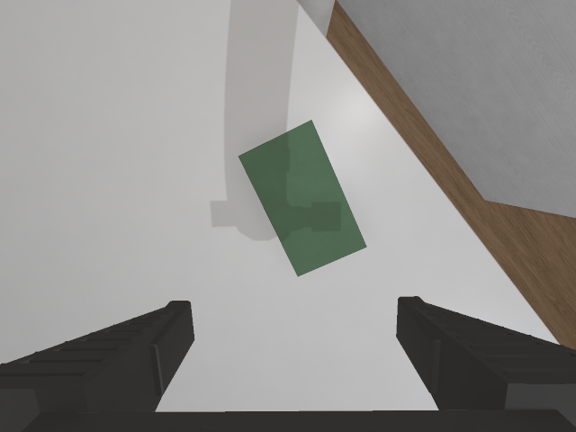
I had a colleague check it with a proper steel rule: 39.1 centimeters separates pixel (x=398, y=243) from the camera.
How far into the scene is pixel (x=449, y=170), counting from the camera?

98.4 centimeters

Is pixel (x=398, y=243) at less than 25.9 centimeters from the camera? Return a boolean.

false

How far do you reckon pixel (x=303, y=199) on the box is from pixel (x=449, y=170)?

88.1 centimeters

